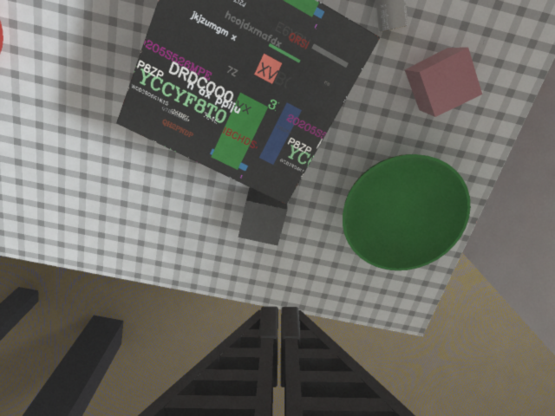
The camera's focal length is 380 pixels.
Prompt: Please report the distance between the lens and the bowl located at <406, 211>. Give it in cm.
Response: 43.2 cm.

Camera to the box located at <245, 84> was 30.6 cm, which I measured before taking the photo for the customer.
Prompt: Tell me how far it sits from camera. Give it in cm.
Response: 30.6 cm.

